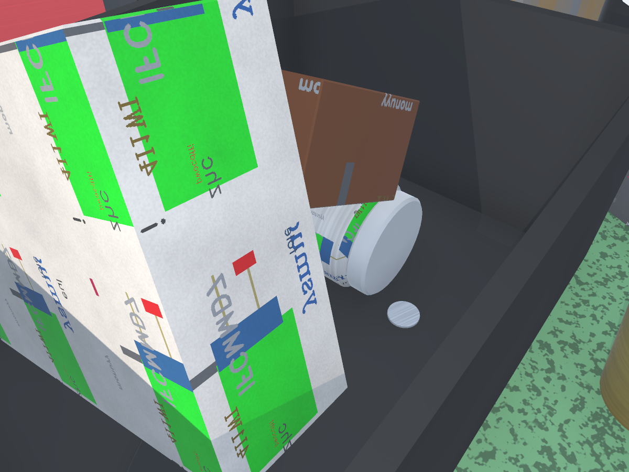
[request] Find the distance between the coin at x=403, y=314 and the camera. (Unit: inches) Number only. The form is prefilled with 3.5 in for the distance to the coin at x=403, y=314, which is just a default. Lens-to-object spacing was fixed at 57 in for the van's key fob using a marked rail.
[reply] 14.5
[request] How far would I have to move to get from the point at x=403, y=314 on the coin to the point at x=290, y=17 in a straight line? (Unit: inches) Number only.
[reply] 10.8
